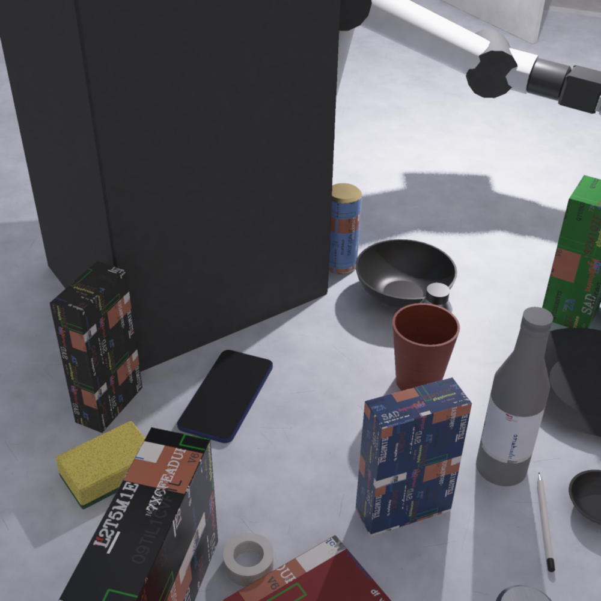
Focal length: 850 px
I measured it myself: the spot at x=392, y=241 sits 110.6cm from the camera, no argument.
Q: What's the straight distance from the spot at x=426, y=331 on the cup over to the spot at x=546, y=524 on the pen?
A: ~24.8cm.
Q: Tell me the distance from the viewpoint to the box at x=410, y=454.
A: ~74.2cm.
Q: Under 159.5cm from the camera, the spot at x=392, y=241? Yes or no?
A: Yes.
